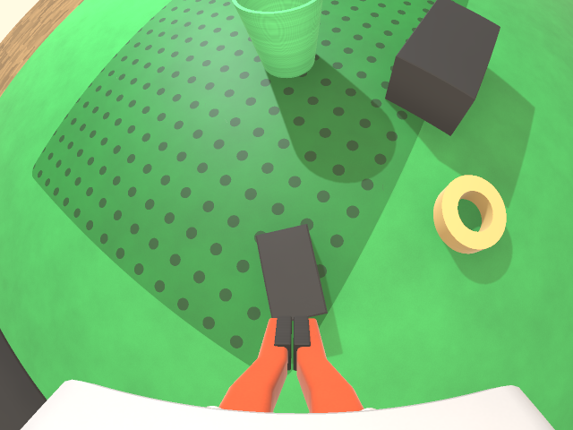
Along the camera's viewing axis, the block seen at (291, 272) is 194 mm out.
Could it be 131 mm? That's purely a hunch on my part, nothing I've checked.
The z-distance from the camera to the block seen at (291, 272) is 194 mm.
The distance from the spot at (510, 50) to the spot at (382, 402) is 399 mm.
